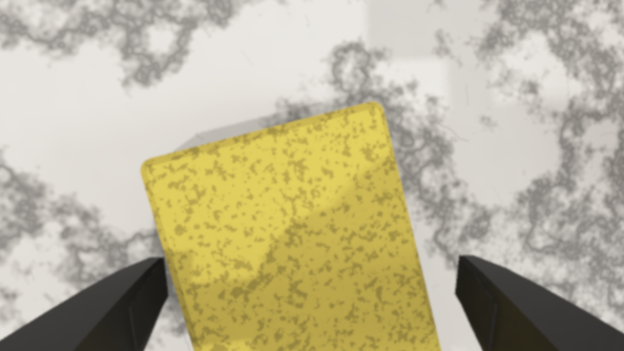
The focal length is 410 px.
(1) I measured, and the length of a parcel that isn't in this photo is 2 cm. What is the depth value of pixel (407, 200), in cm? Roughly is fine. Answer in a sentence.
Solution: Pixel (407, 200) has a depth from the camera of 14 cm.
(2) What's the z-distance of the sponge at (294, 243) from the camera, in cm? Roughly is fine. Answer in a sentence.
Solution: Relative to the camera, the sponge at (294, 243) sits at a depth of 10 cm.
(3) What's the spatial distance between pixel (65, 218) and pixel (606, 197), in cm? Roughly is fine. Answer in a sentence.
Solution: Between pixel (65, 218) and pixel (606, 197), the distance is 18 cm.
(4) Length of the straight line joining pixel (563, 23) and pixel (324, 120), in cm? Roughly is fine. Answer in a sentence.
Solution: The 3D distance between pixel (563, 23) and pixel (324, 120) comes to 10 cm.
